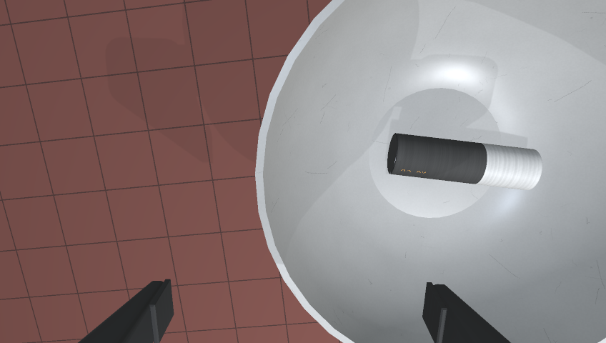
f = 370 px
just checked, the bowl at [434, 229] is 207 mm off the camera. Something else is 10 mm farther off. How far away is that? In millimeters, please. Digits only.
217
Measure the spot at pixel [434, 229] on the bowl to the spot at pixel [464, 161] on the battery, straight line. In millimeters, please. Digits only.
48
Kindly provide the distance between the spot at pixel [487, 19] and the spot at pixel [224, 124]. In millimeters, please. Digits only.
139
